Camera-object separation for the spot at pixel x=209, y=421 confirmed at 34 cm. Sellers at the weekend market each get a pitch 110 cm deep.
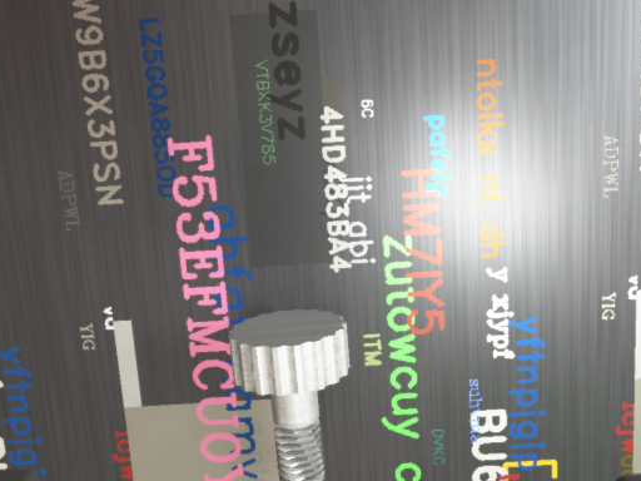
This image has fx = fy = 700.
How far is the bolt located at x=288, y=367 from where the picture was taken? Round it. 28 cm.
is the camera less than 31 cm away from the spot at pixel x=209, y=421 nope
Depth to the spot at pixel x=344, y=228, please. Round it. The camera is 32 cm from the spot at pixel x=344, y=228.
